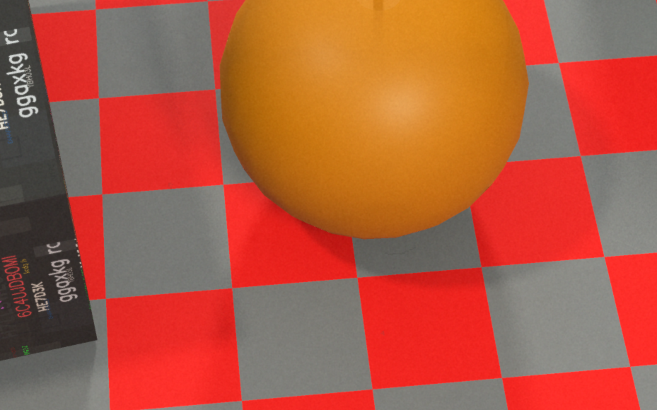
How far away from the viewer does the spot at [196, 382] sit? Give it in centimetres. Depth: 43.4 cm.
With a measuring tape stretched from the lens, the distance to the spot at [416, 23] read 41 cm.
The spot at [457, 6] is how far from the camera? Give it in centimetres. It's 41.6 cm away.
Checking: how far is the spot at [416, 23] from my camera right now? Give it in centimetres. That's 41 cm.
